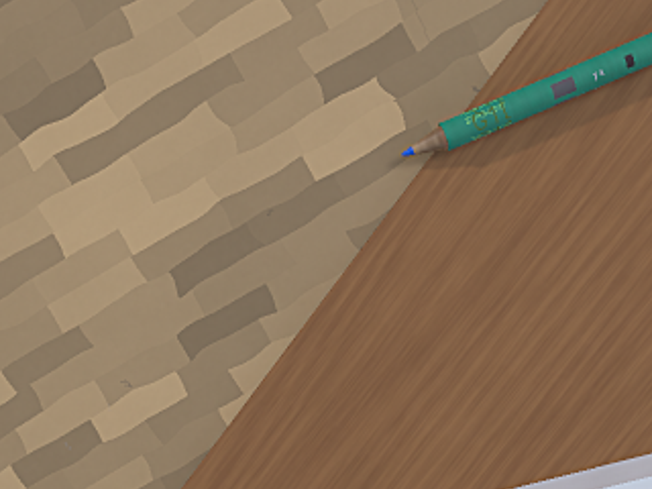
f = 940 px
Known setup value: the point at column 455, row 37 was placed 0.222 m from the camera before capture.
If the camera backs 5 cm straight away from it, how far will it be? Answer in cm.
27.2 cm.
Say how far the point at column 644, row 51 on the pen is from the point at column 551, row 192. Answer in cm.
3.6 cm.
